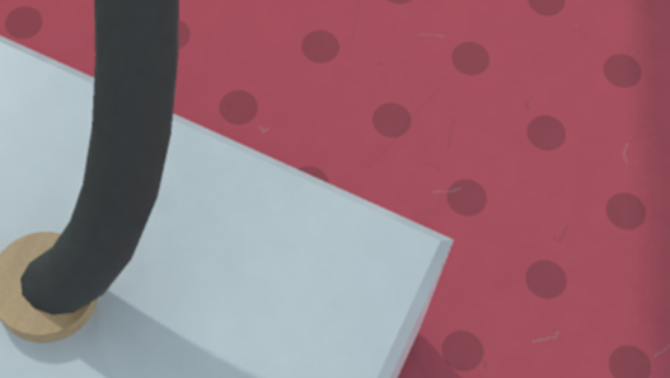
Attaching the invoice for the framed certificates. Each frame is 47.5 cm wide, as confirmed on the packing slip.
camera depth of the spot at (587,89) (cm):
33
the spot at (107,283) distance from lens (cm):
22.5
